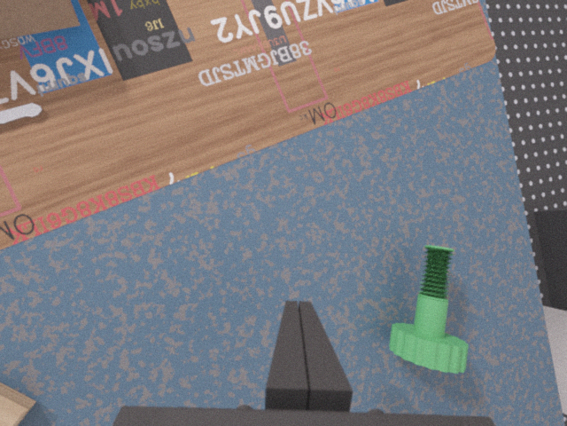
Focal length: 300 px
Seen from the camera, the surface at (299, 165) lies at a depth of 8.6 inches.
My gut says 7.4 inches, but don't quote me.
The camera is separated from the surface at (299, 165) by 8.6 inches.
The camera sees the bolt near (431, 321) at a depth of 8 inches.
